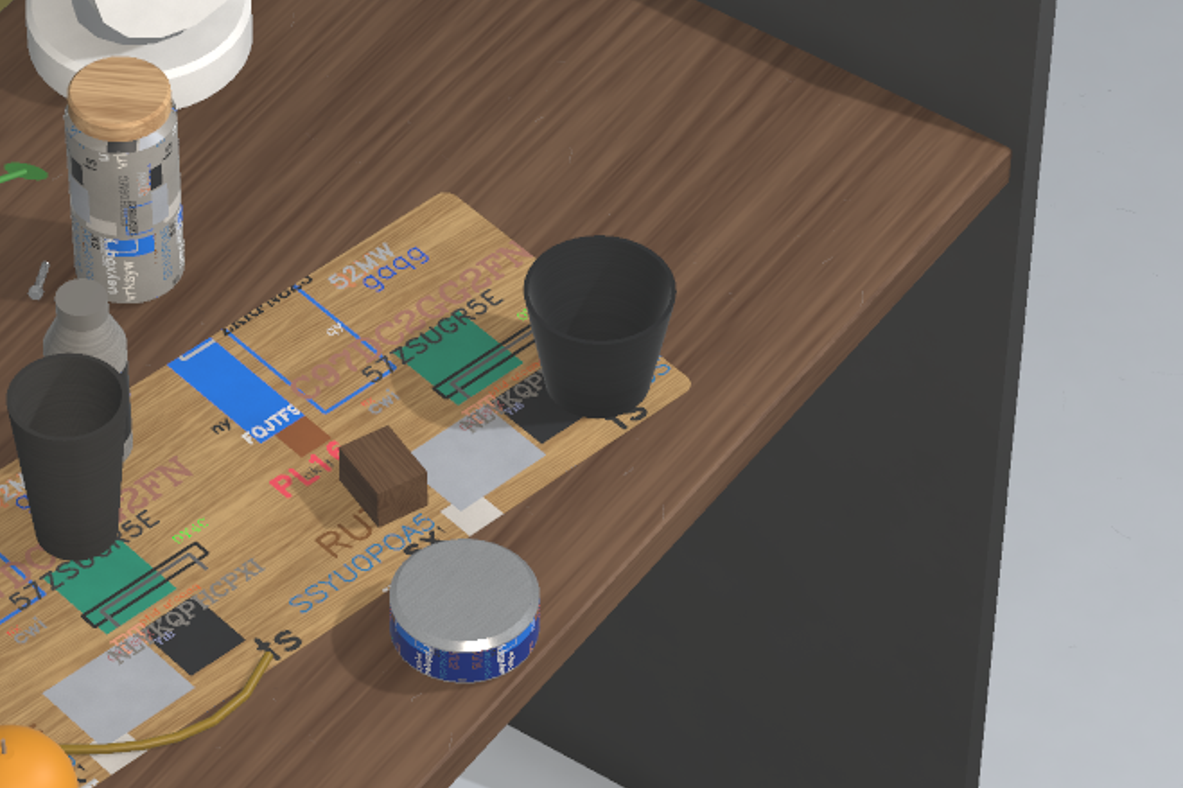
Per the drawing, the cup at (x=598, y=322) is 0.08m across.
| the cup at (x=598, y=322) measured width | 0.08m. |
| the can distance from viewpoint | 3.37m. |
